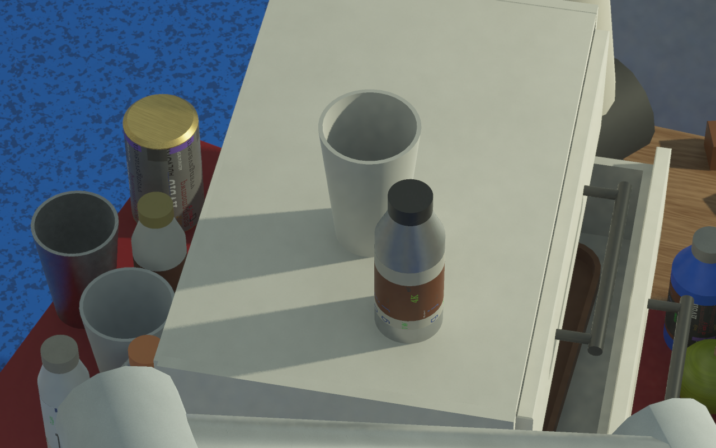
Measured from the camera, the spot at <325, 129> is 1.79 m away.
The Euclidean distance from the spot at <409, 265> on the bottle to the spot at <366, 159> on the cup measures 0.14 m.
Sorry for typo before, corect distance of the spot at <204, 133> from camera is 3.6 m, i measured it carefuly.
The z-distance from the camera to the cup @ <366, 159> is 1.84 m.
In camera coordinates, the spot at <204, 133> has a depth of 3.6 m.
